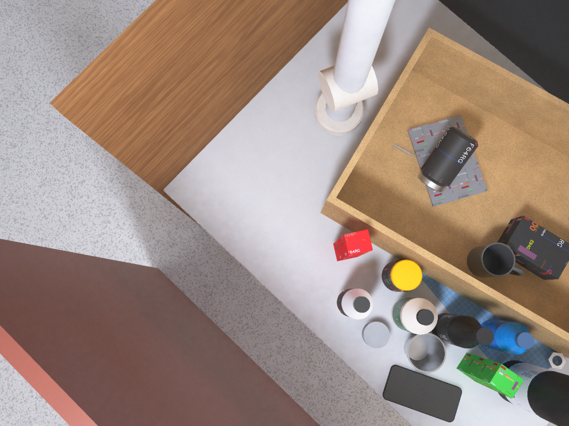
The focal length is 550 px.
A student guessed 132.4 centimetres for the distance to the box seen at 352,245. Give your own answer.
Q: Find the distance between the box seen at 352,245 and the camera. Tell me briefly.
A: Along the camera's viewing axis, the box seen at 352,245 is 99.3 centimetres out.
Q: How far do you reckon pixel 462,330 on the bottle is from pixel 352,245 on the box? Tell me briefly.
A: Straight-line distance, pixel 462,330 on the bottle to pixel 352,245 on the box: 25.5 centimetres.
